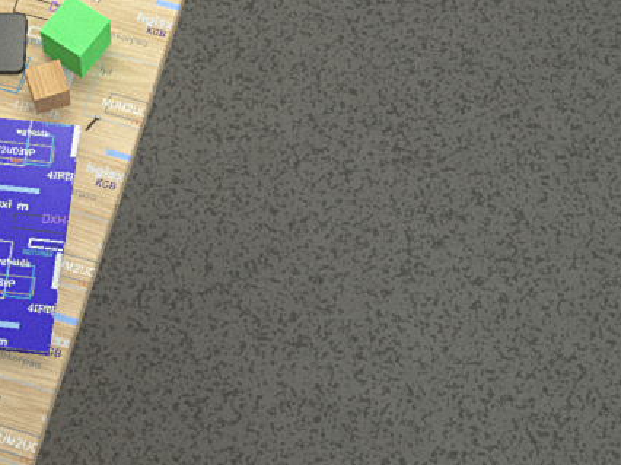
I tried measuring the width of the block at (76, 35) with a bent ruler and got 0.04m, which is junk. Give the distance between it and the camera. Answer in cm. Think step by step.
Real size ~ 6.5 cm
Endpoints: (50, 18), (102, 53)
Size in the image = sqrt((102 - 50)**2 + (53 - 18)**2) = 63 px
Focal length ~ 1500 px
Depth = focal length * real size / size in the image = 1500 * 6.5 / 63 = 154.8 cm
